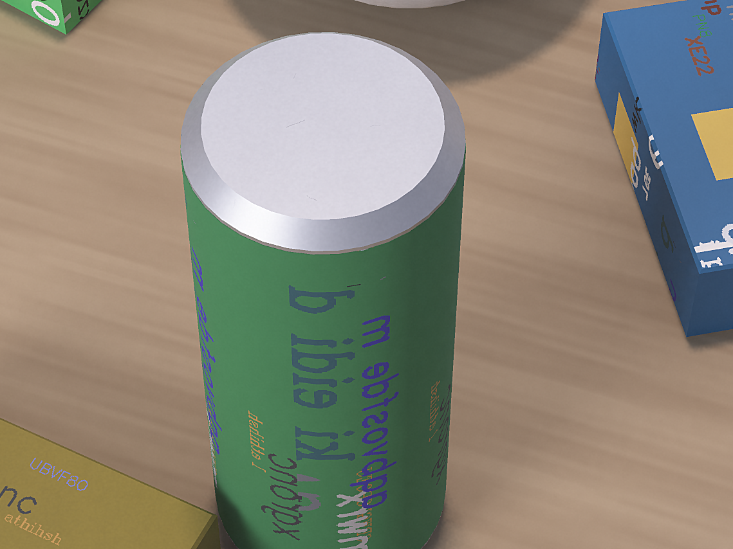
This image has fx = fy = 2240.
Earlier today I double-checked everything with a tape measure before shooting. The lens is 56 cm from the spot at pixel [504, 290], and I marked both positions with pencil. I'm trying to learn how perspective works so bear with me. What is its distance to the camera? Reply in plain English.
The depth is 56 cm.
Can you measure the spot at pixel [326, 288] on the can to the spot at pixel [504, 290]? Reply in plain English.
I get 15.3 cm.
